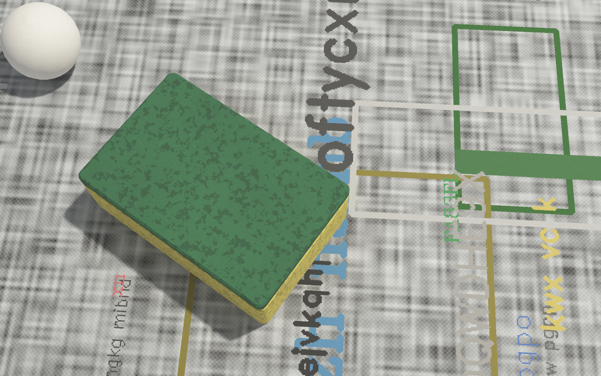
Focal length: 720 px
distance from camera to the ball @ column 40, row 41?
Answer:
14.2 inches
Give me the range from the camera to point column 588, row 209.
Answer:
14.2 inches
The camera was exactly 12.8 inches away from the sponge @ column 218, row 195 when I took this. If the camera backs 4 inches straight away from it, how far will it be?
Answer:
16.8 inches
